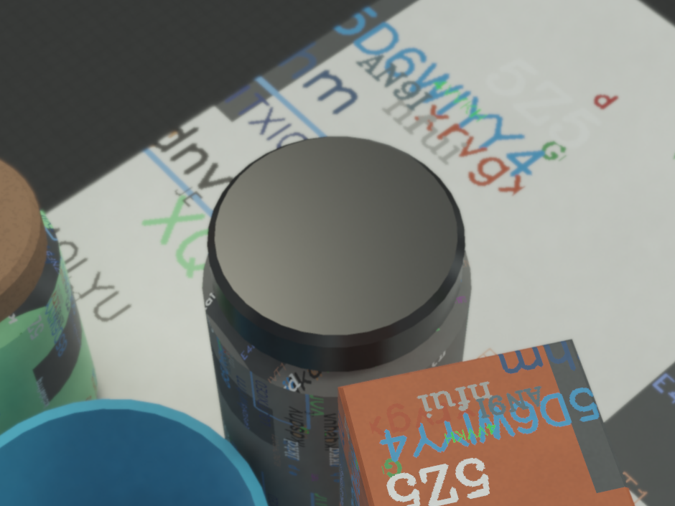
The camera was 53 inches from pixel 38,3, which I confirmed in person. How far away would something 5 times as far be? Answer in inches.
265 inches

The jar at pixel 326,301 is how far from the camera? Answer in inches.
12.1 inches

